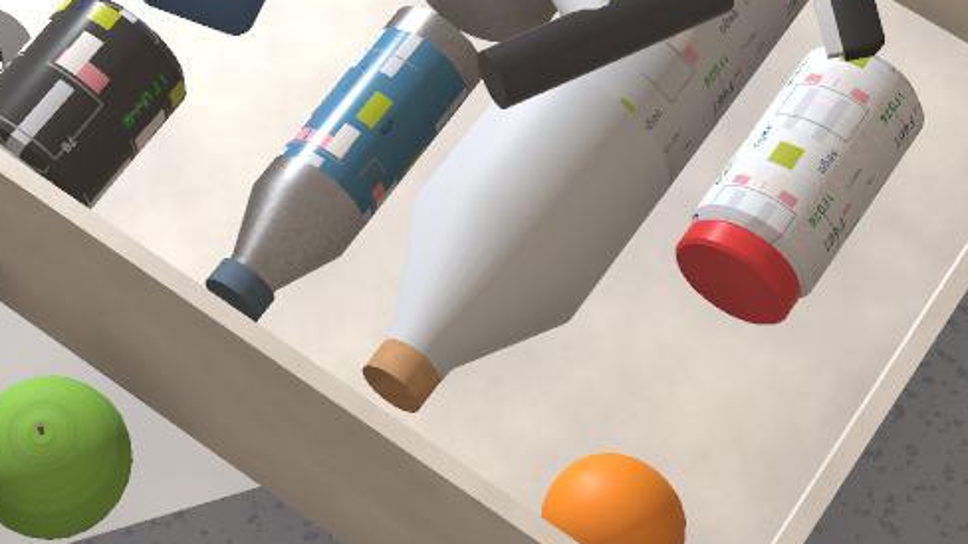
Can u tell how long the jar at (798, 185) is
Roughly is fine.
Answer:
14 centimetres or so.
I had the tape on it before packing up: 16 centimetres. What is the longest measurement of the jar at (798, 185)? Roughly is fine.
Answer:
It's 16 centimetres long.
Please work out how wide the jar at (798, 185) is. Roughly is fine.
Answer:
7 centimetres wide.
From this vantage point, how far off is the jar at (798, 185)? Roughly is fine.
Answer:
Depth: 108 centimetres.
